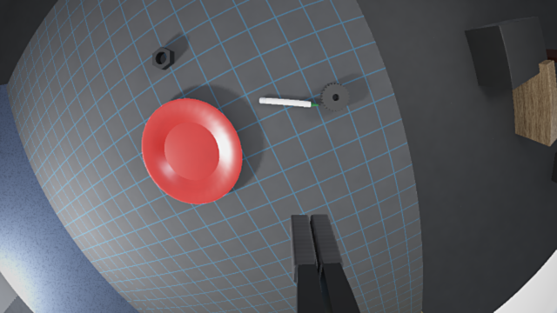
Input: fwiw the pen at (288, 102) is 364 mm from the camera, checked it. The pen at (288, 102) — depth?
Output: The answer is 364 mm.
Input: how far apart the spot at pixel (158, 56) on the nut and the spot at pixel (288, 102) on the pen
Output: Straight line: 249 mm.
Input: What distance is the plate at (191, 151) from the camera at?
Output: It's 395 mm away.
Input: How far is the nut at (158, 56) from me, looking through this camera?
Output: 334 mm.
